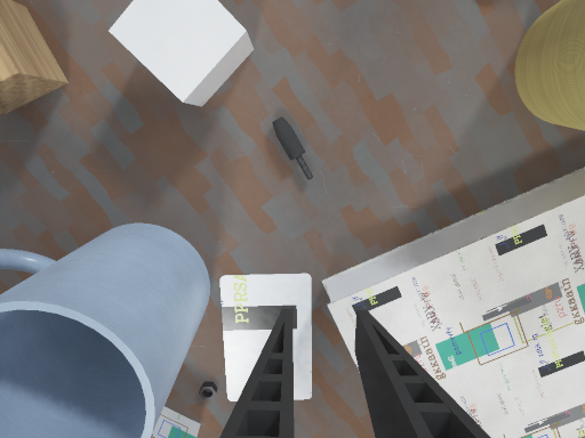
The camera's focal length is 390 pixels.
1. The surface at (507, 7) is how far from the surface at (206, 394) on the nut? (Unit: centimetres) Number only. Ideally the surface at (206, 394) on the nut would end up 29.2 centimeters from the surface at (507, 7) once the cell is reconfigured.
27.7
